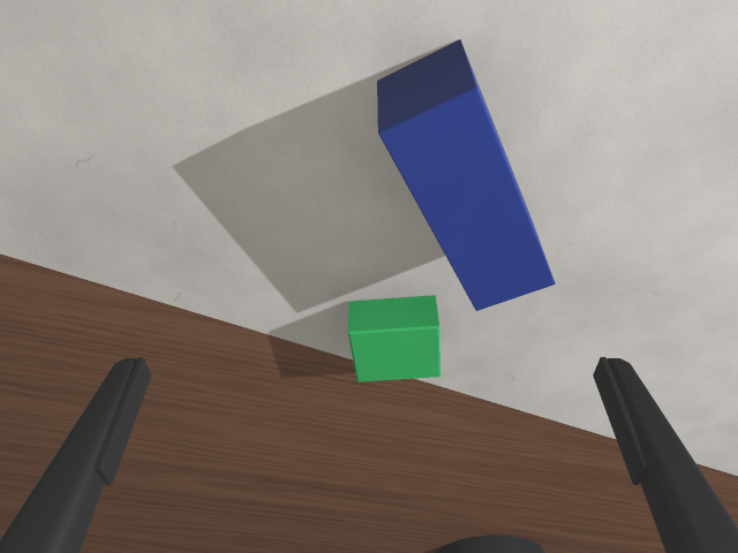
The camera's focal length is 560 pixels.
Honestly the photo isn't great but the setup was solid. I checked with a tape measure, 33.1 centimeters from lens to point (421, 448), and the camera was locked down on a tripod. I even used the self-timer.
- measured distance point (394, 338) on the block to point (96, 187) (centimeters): 13
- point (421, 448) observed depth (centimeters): 33.1
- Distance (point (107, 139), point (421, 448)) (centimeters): 23.5
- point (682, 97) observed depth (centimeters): 18.7
